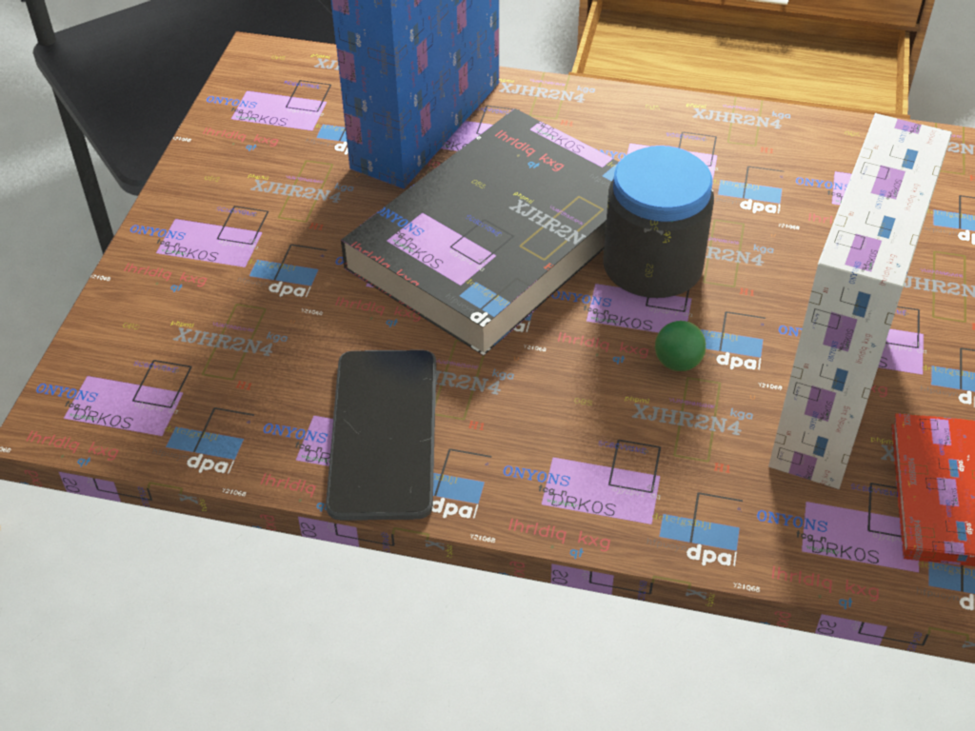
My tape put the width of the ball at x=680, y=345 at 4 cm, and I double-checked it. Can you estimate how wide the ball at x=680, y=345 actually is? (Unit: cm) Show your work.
Physical size = 4.0 cm, as given
So the width is 4.0 cm.
